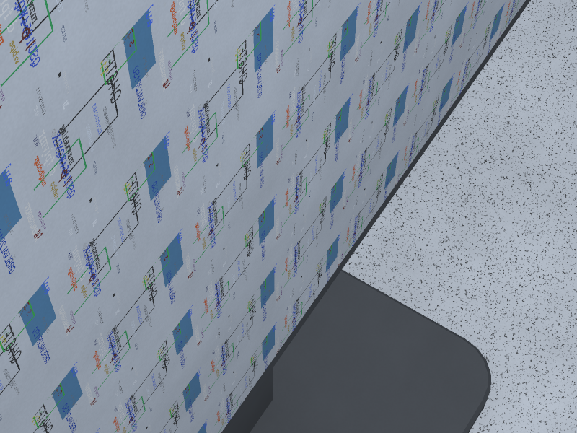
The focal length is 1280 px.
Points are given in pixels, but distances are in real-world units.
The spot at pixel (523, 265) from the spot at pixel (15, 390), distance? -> 41.5 cm
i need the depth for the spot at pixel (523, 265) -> 69 cm
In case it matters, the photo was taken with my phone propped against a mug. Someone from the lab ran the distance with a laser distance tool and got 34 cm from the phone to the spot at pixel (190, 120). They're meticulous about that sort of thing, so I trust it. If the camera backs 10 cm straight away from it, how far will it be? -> 44 cm
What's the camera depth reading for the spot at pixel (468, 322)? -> 67.4 cm
